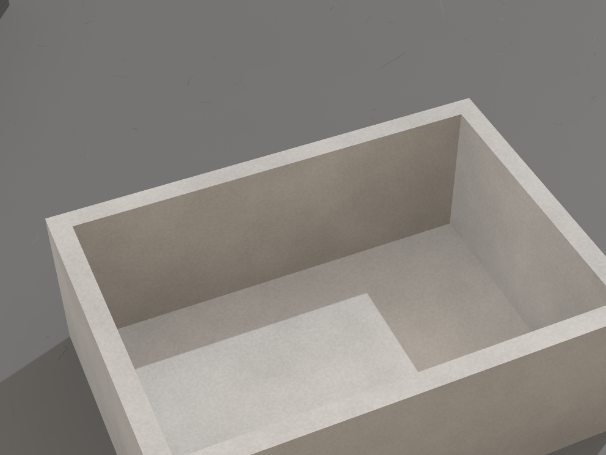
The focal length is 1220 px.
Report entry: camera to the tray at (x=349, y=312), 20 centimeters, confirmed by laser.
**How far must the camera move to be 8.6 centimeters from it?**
11.4 centimeters

